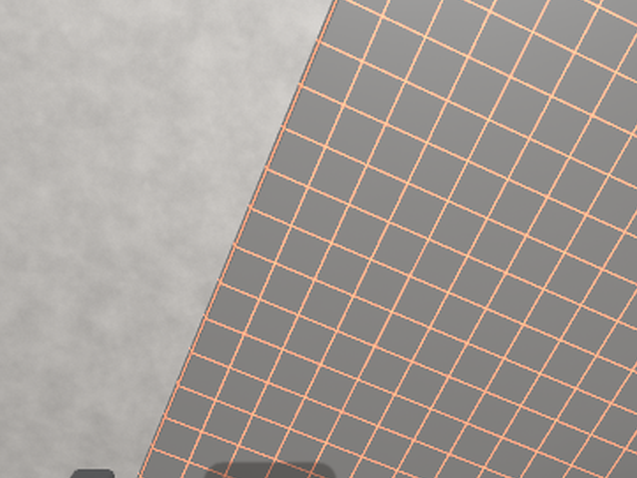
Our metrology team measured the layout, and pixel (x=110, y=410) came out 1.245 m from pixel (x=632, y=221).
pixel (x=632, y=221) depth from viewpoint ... 0.179 m
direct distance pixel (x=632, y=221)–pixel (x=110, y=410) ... 1.245 m
